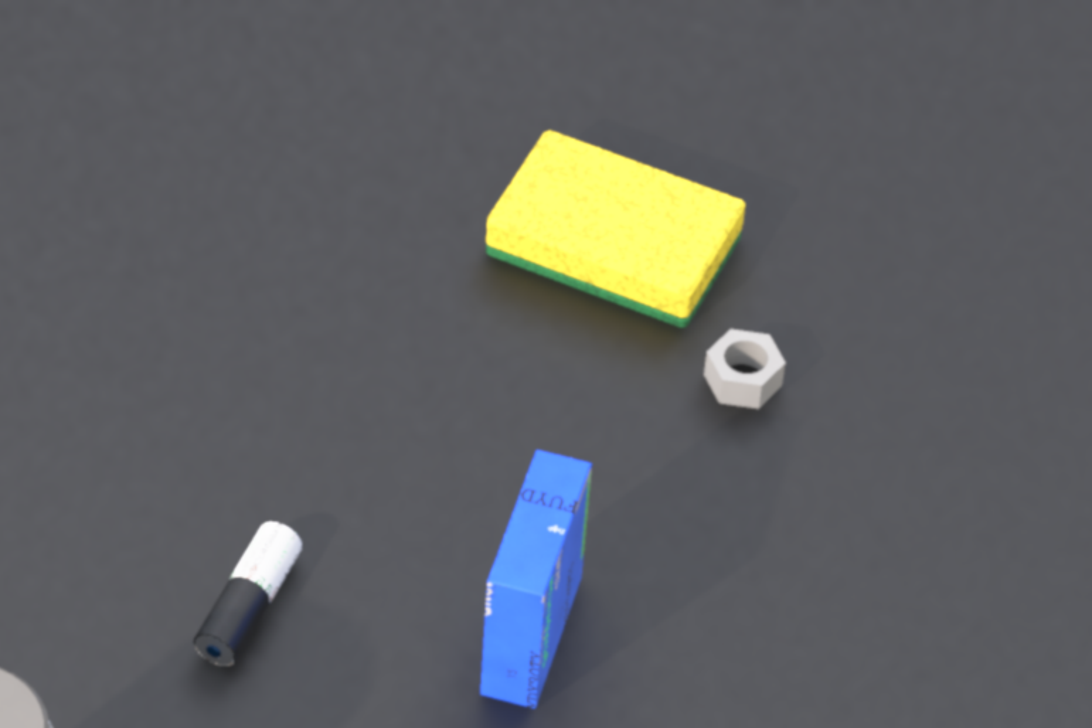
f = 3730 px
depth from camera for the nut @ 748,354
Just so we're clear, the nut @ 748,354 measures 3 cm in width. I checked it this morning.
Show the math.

Real size = 3.0 cm (from the question)
Opposite edges: (705, 363), (782, 374)
Size in pixels = sqrt((782 - 705)^2 + (374 - 363)^2) = 78 px
Distance from the camera = focal length * real size / size in pixels = 3730 * 3.0 / 78 = 143.5 cm
